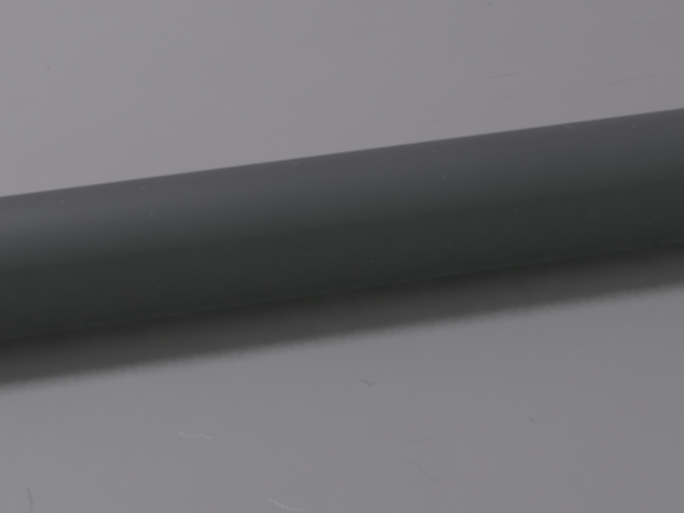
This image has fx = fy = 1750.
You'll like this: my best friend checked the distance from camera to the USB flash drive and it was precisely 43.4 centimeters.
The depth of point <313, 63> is 41.3 centimeters.
